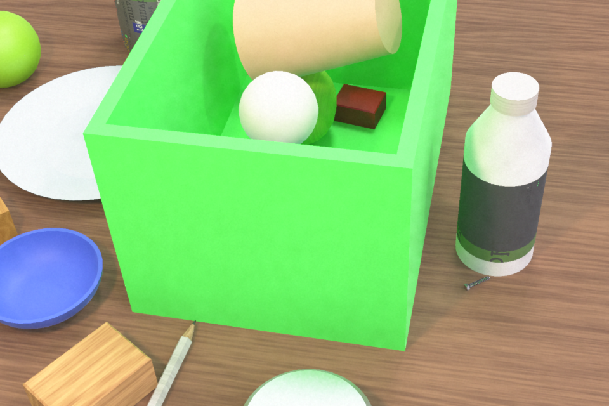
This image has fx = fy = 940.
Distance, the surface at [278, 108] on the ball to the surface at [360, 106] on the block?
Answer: 176 millimeters
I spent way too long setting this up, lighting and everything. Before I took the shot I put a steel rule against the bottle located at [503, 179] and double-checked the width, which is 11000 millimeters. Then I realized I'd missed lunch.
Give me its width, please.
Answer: It looks closer to 56 millimeters, so I'd double-check that 11000 millimeters.
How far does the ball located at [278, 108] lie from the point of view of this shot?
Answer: 647 millimeters
